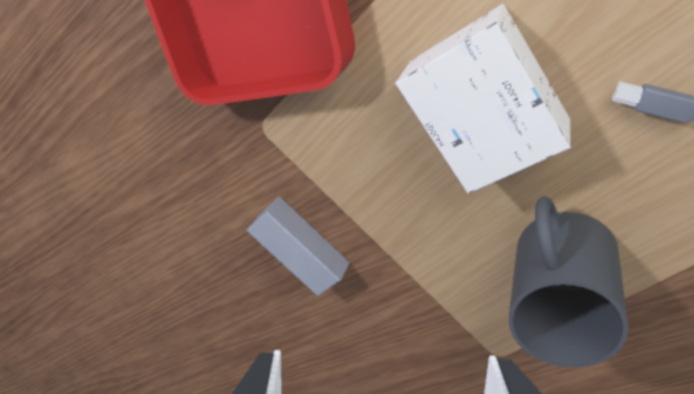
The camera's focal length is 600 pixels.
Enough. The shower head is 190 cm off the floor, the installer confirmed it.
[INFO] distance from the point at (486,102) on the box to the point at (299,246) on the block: 21.6 cm
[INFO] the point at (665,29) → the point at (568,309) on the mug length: 21.5 cm
